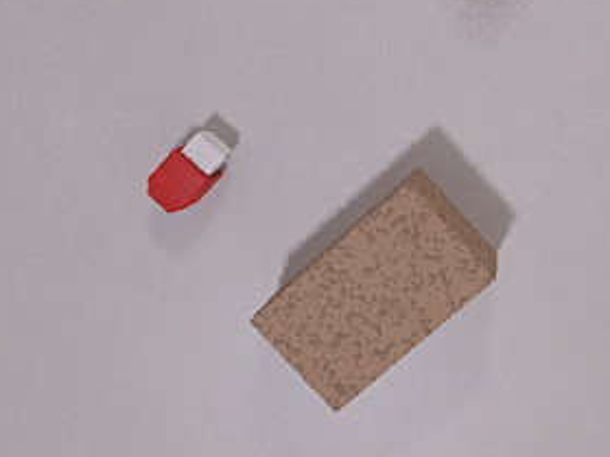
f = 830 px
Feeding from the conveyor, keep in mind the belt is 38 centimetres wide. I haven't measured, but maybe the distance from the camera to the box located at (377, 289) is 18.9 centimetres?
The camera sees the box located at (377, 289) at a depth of 30.6 centimetres.
